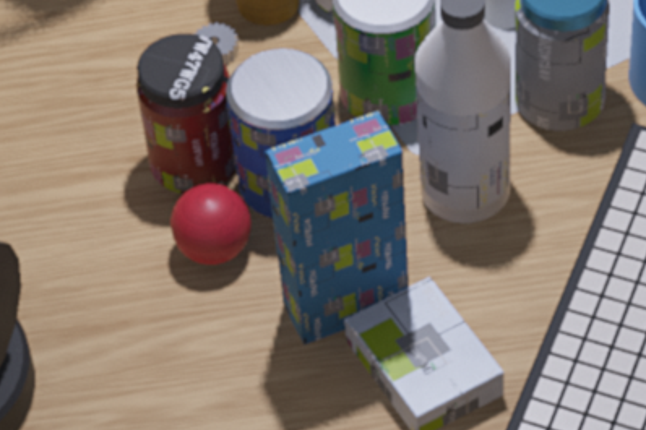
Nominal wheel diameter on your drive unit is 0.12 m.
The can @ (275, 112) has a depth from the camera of 1.55 m.
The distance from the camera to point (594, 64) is 1.61 m.
